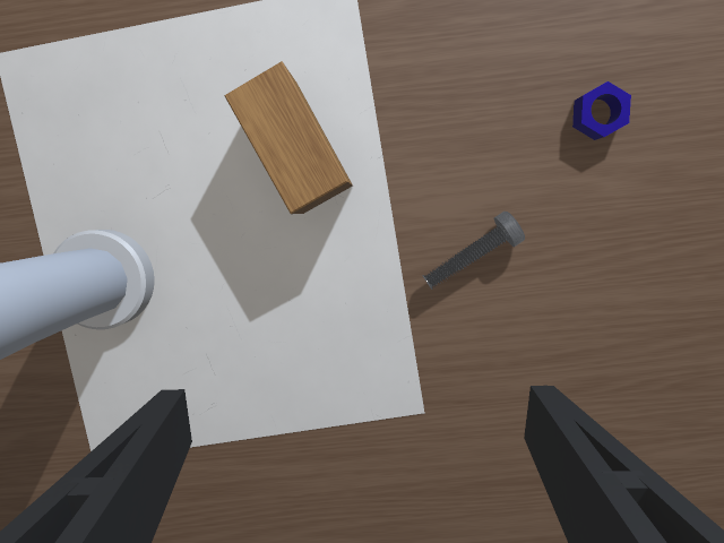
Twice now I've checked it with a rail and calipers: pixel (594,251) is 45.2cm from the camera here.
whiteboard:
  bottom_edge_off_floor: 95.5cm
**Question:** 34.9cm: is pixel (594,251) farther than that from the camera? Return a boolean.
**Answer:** true

